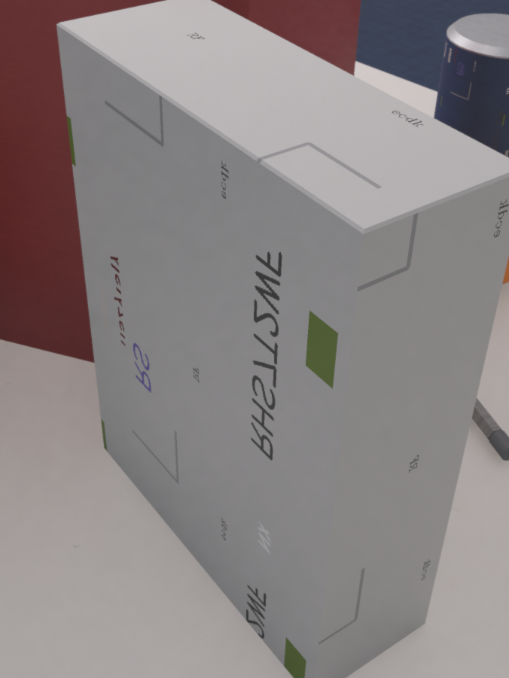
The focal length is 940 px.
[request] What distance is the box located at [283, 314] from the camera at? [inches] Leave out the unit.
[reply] 10.6
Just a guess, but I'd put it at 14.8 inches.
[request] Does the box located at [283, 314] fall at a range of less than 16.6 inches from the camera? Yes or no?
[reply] yes
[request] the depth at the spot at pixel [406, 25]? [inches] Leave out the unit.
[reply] 104.3
